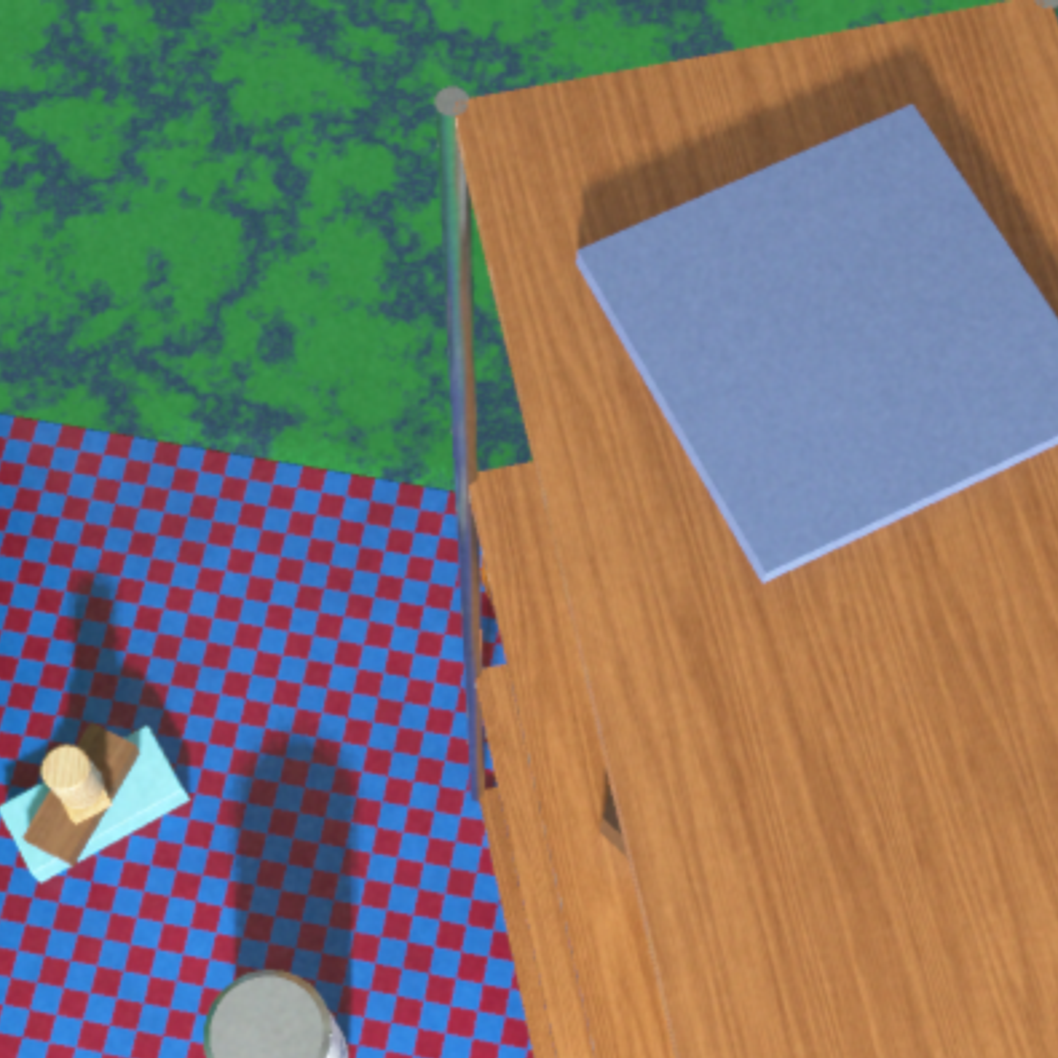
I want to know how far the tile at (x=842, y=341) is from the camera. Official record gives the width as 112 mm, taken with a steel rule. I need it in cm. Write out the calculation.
Actual size = 11.2 cm (from the question)
Opposite edges: (667, 418), (1014, 254)
Size in the image = sqrt((1014 - 667)^2 + (418 - 254)^2) = 384 px
Focal length: about 1860 px
Depth = focal length * actual size / size in the image = 1860 * 11.2 / 384 = 54.2 cm
